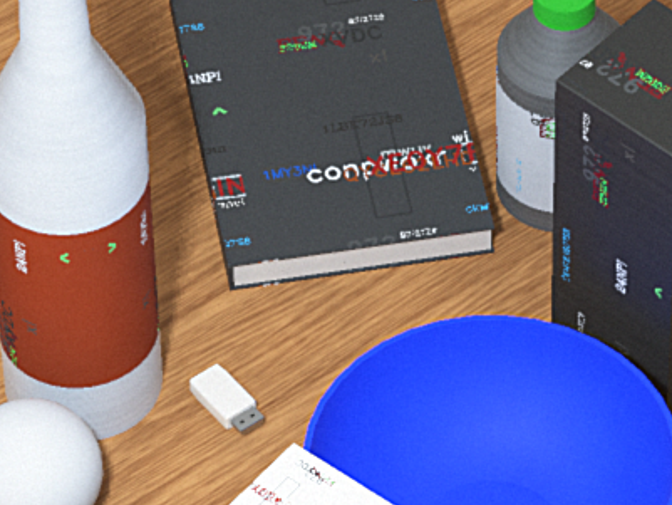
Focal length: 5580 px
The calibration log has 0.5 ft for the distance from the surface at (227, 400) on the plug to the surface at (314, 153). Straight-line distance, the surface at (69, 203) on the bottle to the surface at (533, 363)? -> 0.8 ft.
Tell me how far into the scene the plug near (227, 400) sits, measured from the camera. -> 8.6 ft.
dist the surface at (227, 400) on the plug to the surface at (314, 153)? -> 0.5 ft.
